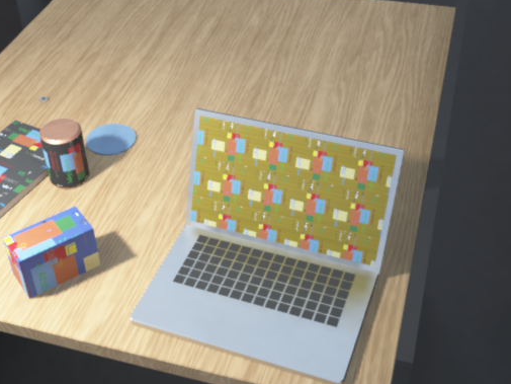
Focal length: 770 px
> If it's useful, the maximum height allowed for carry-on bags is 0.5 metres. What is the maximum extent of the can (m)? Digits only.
0.13
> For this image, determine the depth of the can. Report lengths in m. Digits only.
1.35
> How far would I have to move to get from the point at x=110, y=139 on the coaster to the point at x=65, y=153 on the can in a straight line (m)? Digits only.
0.17
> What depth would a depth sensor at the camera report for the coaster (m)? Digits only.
1.51
